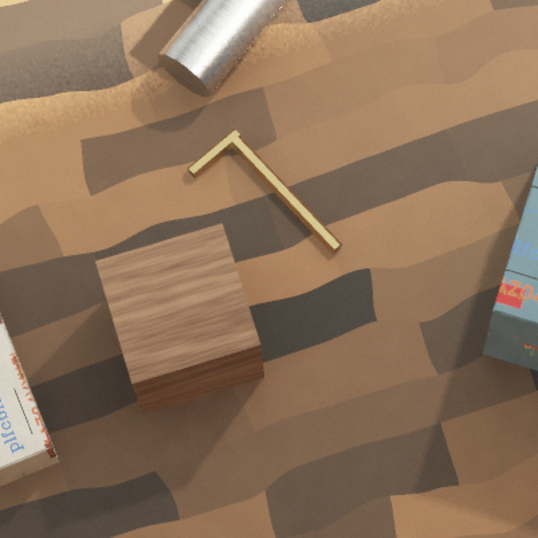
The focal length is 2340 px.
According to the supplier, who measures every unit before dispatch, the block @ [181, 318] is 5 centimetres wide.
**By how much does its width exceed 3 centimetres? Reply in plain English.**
It works out to 2 centimetres.

